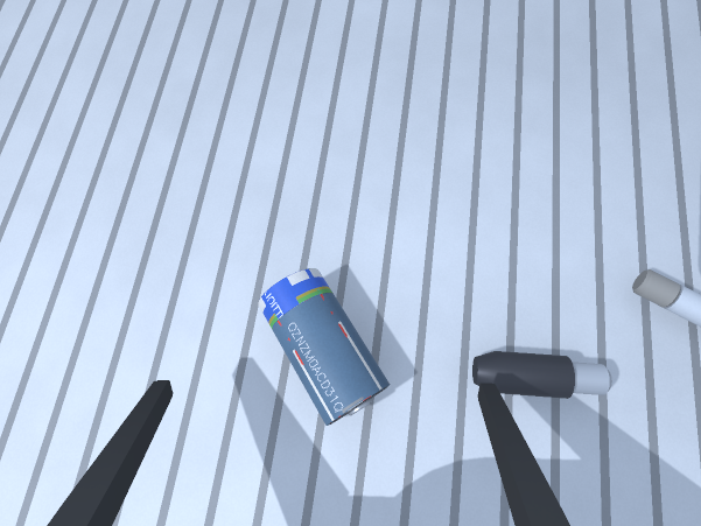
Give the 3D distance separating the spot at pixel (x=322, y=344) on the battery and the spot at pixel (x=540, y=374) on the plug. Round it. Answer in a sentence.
The segment joining the spot at pixel (x=322, y=344) on the battery and the spot at pixel (x=540, y=374) on the plug has a length of 8 cm.
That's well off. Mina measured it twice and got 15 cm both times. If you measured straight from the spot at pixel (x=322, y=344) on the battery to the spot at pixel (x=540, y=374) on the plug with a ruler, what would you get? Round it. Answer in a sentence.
From the spot at pixel (x=322, y=344) on the battery to the spot at pixel (x=540, y=374) on the plug it is 15 cm.
